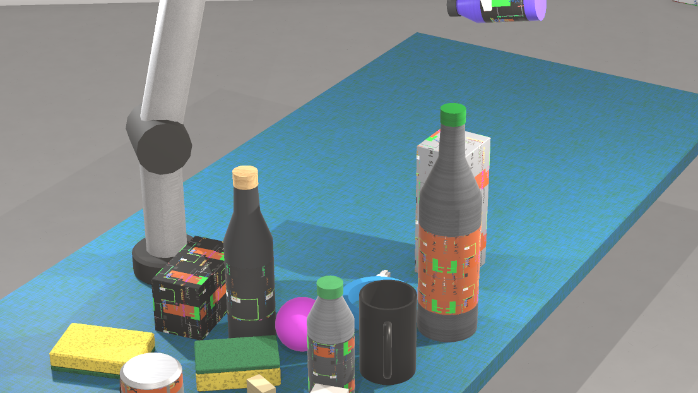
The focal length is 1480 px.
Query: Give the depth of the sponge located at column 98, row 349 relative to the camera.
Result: 1.78 metres
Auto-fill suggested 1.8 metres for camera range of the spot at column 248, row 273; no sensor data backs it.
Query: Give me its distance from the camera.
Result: 1.77 metres
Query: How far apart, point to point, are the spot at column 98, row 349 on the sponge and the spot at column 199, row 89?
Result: 2.56 metres
